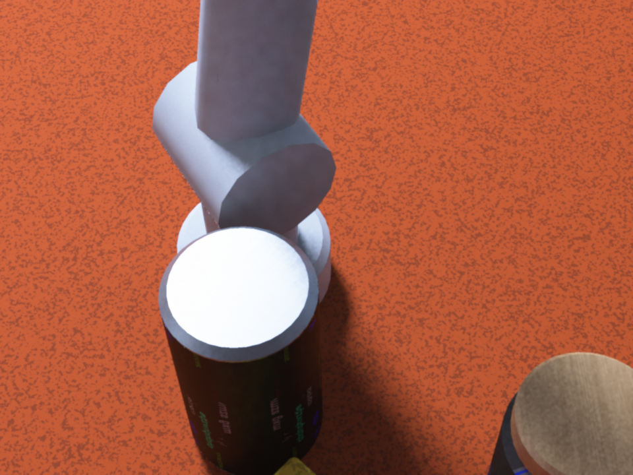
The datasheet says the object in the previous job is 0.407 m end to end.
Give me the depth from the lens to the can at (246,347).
0.413 m

